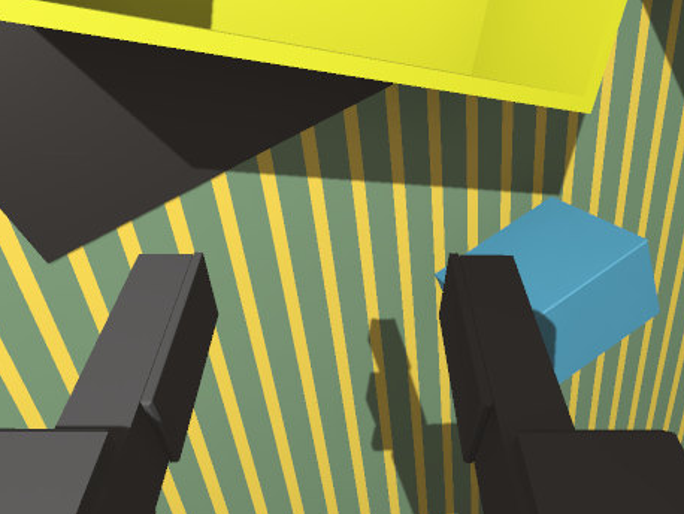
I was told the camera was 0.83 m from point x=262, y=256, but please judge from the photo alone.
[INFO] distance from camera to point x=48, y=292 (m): 0.233
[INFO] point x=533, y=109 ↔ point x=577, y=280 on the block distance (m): 0.099
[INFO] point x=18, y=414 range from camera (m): 0.253
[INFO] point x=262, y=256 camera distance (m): 0.261
